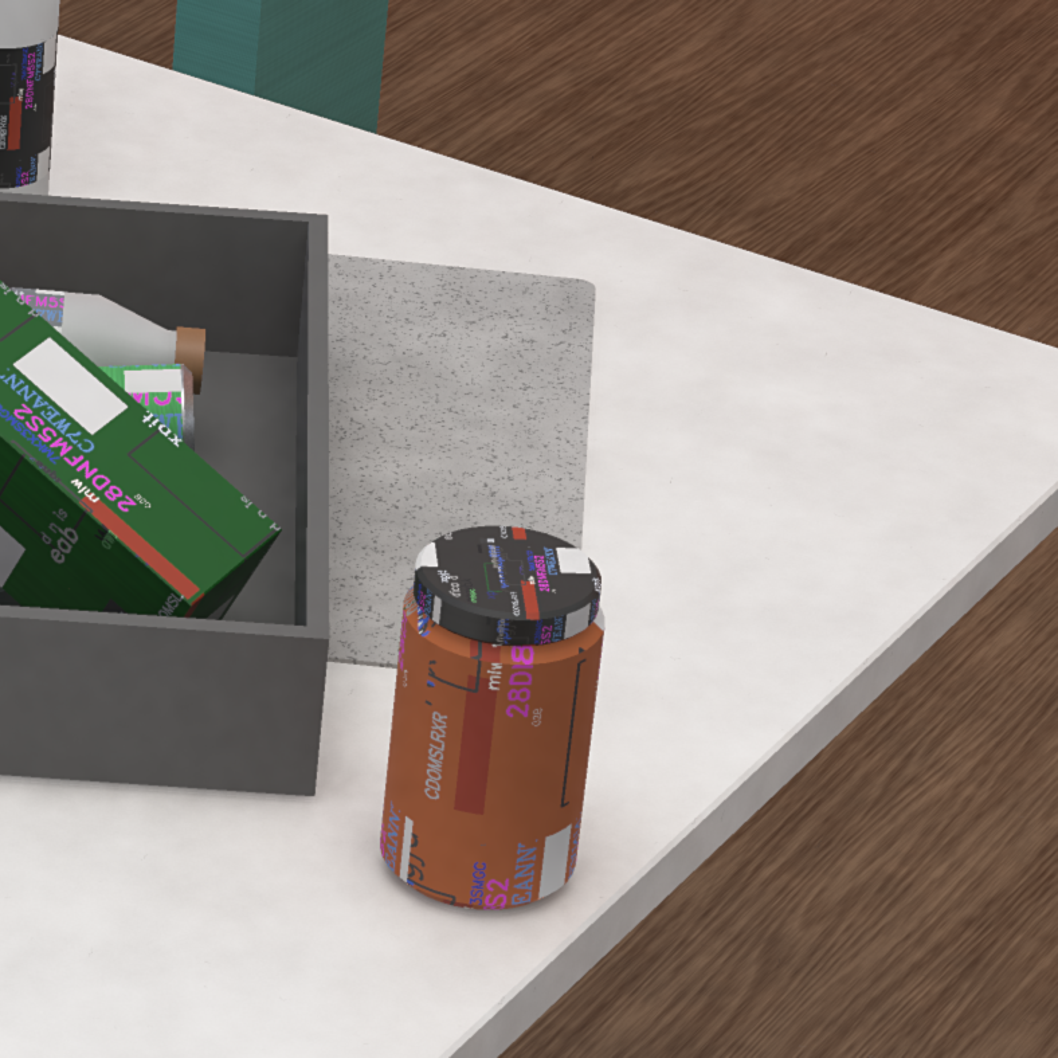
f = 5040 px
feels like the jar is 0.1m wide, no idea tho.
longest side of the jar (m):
0.15
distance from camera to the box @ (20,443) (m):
2.09
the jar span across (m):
0.08
